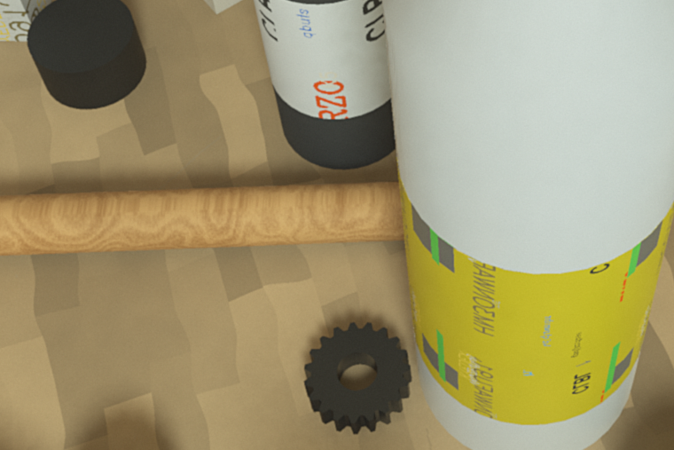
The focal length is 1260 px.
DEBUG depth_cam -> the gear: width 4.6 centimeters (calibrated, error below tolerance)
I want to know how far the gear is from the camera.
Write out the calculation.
True size = 4.6 cm (from the question)
Edges: (305, 389), (410, 366)
Size in pixels = sqrt((410 - 305)^2 + (389 - 366)^2) = 107 px
Depth = focal length * true size / size in pixels = 1260 * 4.6 / 107 = 54.2 cm
